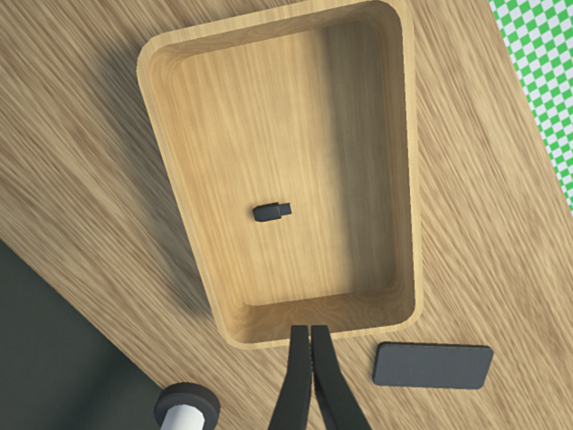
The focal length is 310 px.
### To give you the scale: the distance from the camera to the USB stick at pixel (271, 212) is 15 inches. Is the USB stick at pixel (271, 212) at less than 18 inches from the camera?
yep

